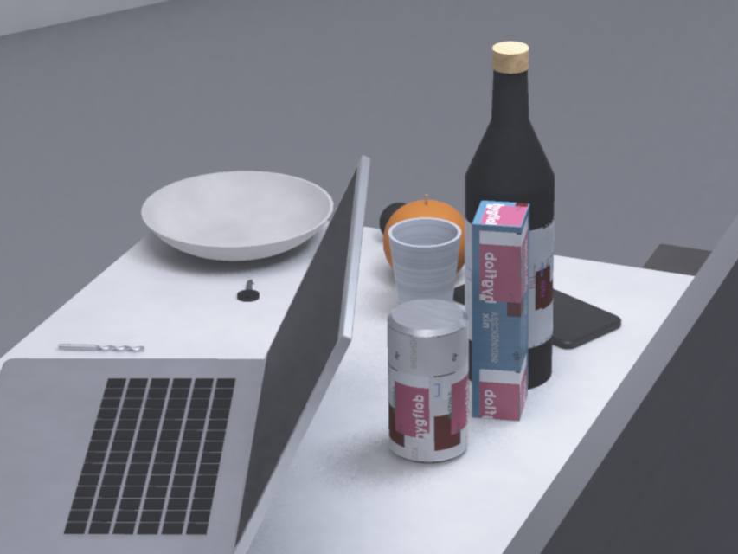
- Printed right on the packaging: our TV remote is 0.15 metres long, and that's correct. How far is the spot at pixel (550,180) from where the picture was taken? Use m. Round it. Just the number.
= 2.2
